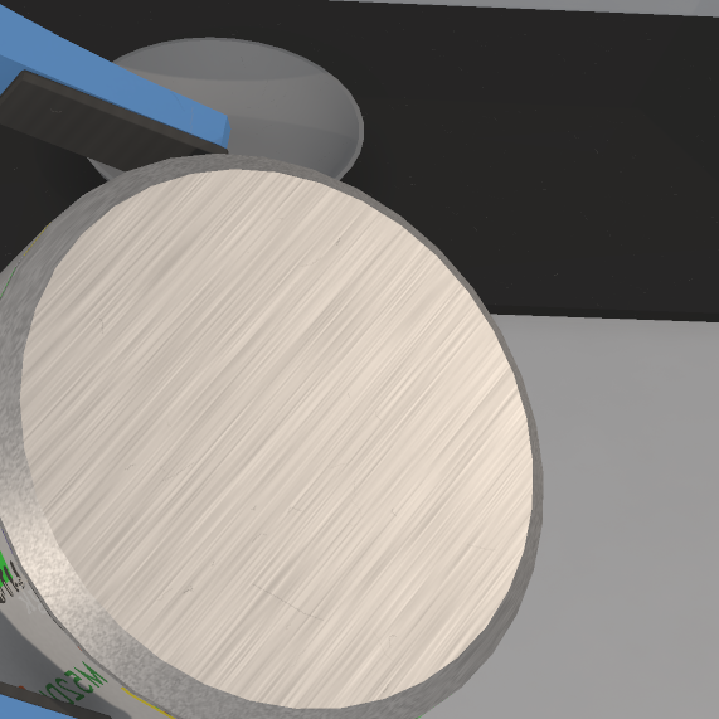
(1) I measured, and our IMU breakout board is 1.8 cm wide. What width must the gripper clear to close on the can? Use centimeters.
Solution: Something like 8.4 cm.
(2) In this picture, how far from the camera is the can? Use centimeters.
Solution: That's 40.5 cm.
